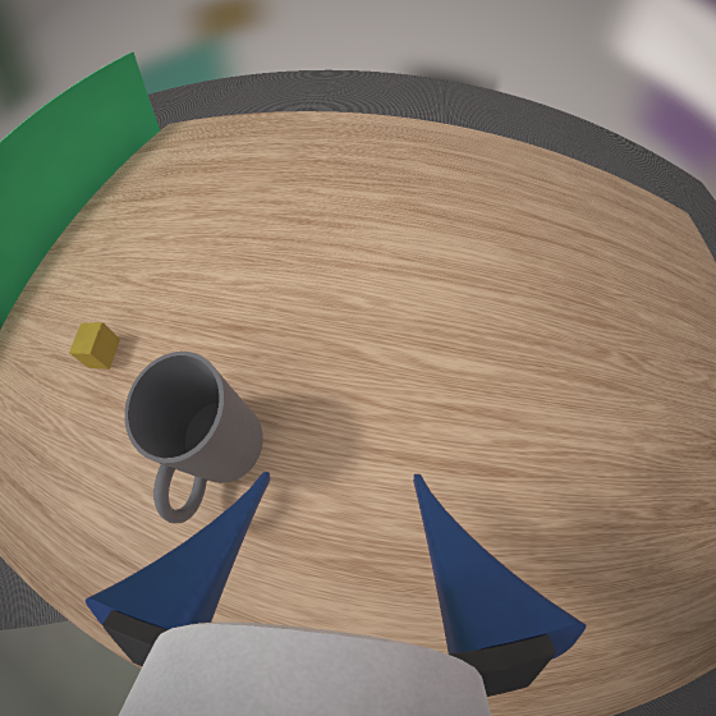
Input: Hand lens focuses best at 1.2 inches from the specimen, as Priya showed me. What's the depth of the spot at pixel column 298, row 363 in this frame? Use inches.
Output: approximately 11.5 inches
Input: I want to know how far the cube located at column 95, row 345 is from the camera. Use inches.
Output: approximately 10.3 inches
